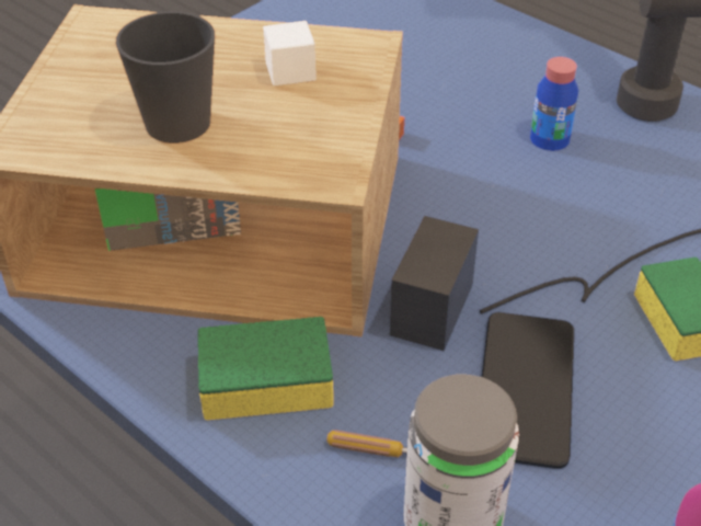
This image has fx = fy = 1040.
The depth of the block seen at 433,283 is 883 mm.
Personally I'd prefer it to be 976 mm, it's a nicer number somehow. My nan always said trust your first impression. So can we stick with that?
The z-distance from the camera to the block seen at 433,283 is 883 mm.
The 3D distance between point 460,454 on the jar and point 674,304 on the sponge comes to 324 mm.
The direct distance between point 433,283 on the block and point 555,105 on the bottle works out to 310 mm.
